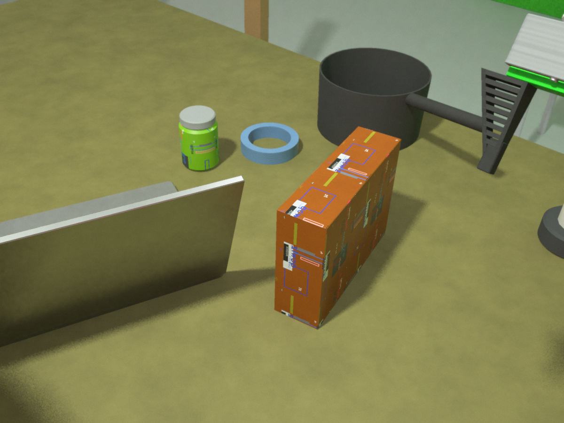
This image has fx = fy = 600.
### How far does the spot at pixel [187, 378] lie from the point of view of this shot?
26.9 inches

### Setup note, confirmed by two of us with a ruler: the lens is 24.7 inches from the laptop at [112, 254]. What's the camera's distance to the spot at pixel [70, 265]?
24.1 inches

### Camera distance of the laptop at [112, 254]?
24.7 inches

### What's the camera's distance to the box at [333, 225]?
25.2 inches

